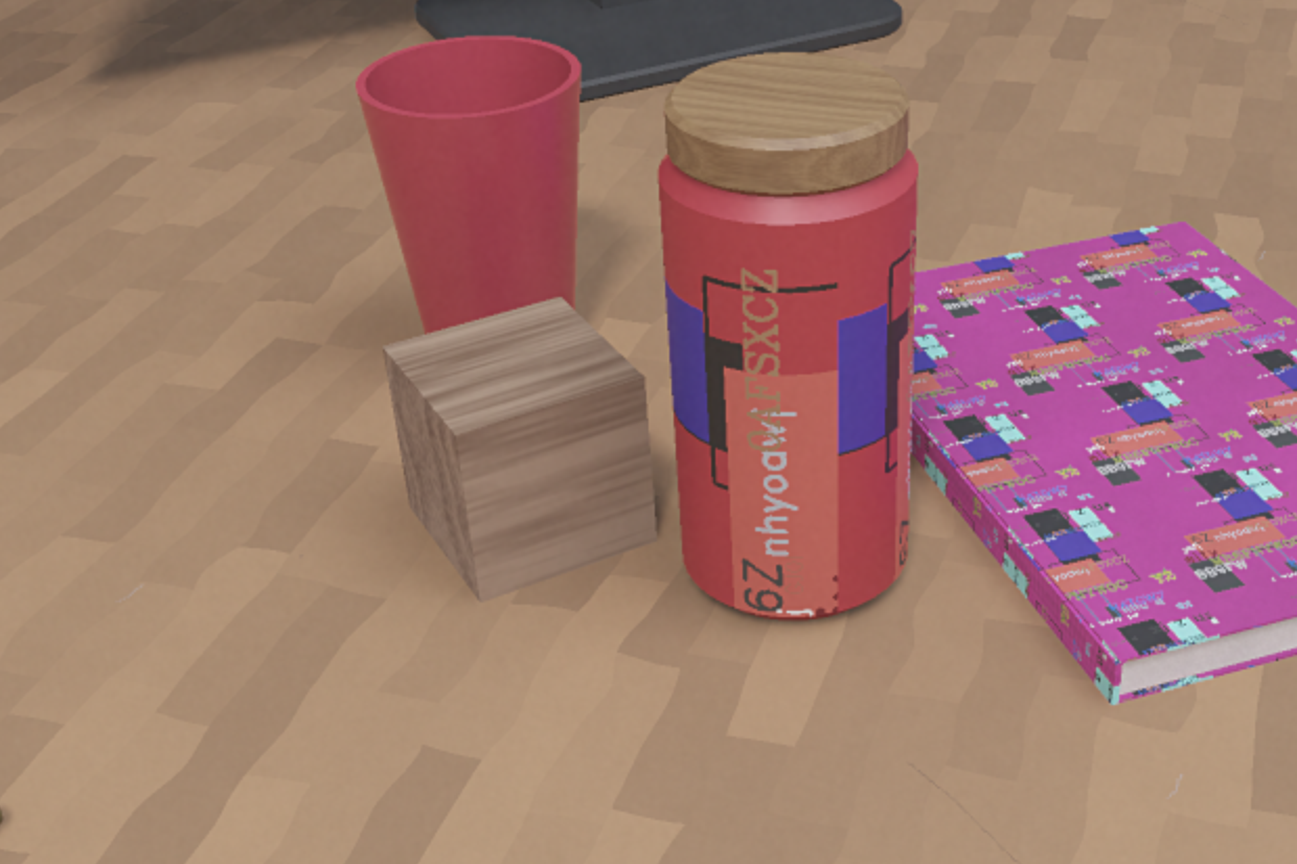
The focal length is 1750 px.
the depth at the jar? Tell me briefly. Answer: The depth of the jar is 44 cm.
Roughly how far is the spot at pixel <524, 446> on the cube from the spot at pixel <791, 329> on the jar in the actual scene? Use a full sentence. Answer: The spot at pixel <524, 446> on the cube and the spot at pixel <791, 329> on the jar are 9.5 cm apart.
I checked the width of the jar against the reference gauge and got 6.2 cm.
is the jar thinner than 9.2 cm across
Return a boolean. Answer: true
